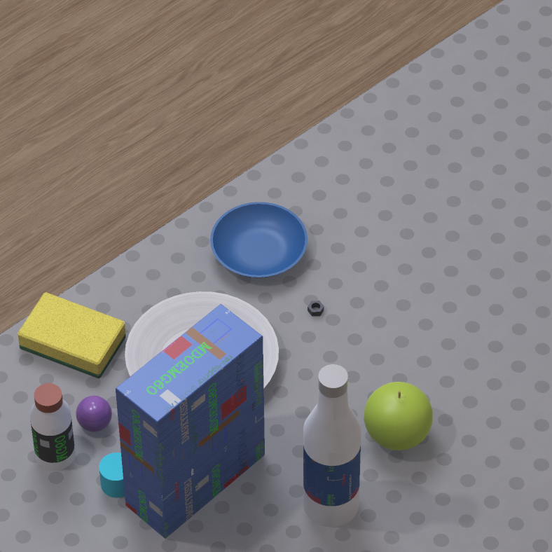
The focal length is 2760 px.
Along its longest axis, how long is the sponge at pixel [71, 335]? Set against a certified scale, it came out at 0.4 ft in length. You said it's 0.4 ft.
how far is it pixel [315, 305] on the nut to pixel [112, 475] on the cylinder It comes to 1.2 ft.
